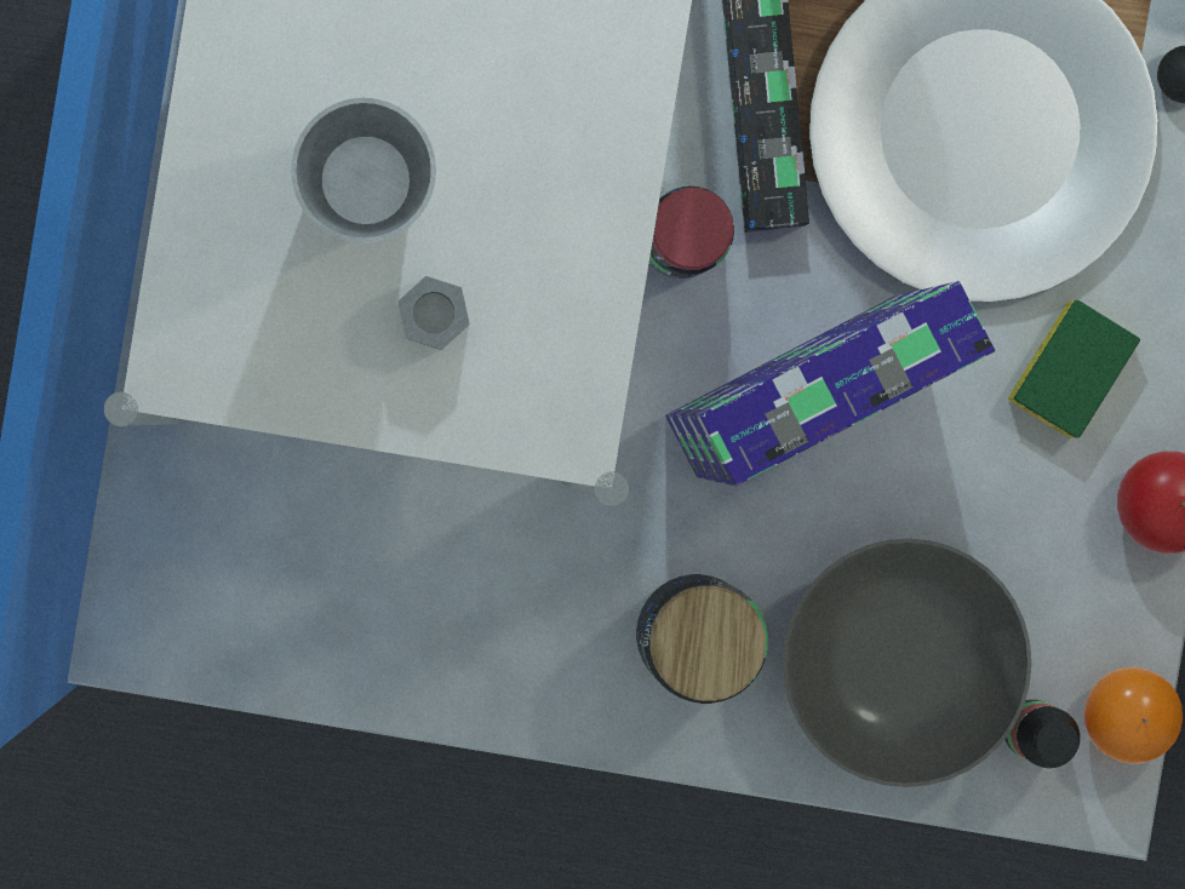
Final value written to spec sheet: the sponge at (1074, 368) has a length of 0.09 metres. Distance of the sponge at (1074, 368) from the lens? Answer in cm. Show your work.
Real span = 9.0 cm (as stated)
Opposite edges: (1042, 420), (1105, 318)
Span in pixels = sqrt((1105 - 1042)^2 + (420 - 318)^2) = 120 px
Focal length ≈ 3140 px
Distance = focal length * real span / span in pixels = 3140 * 9.0 / 120 = 235.5 cm
